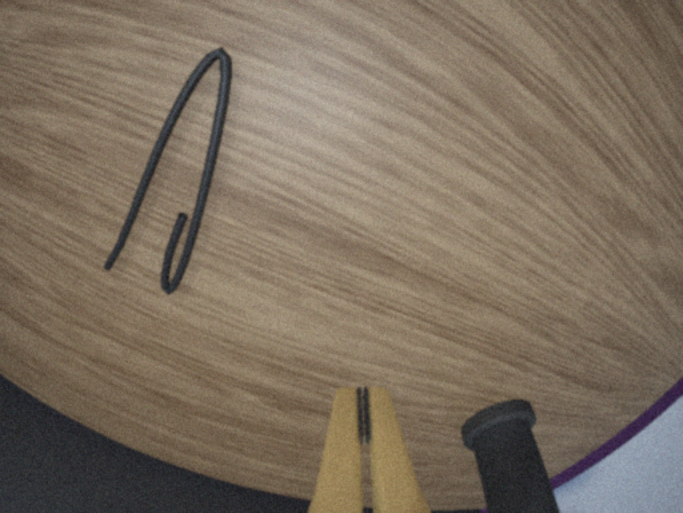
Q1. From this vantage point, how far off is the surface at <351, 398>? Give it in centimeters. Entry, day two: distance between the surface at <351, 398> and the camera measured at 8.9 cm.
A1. 8.9

